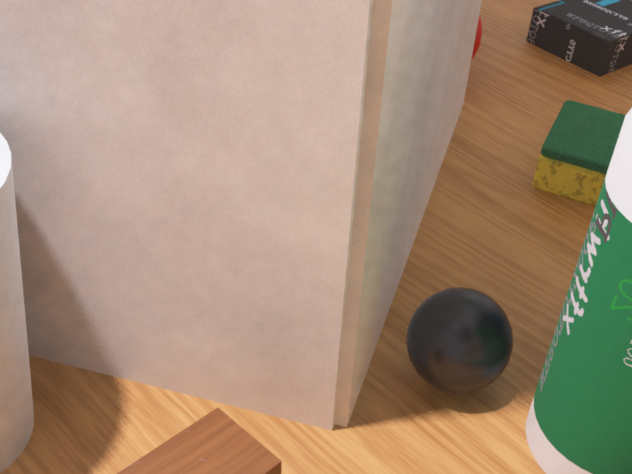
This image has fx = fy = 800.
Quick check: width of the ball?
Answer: 4.1 cm
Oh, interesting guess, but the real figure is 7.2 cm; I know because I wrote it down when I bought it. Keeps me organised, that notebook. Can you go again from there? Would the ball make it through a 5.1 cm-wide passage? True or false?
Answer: false
